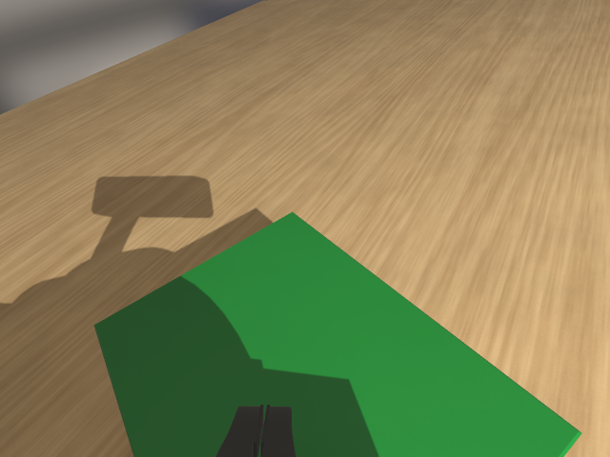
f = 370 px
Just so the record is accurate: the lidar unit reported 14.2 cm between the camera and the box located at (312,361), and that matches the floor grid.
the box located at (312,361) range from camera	14.2 cm
